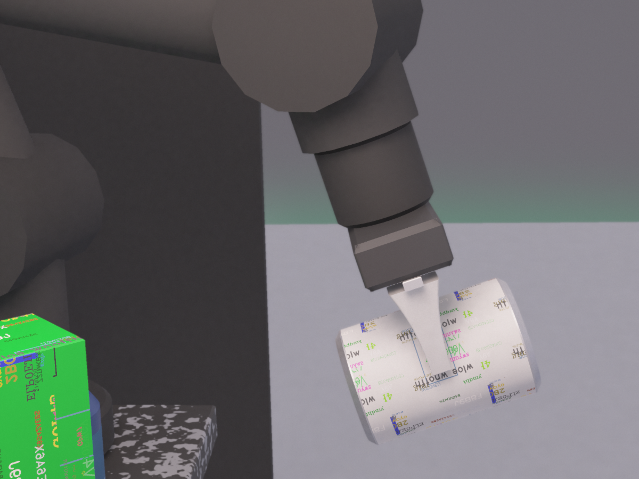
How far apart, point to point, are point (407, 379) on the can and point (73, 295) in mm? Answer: Roughly 596 millimetres in a straight line.
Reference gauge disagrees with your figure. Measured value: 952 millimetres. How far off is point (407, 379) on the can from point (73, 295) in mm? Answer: No need to estimate: it's 952 millimetres.
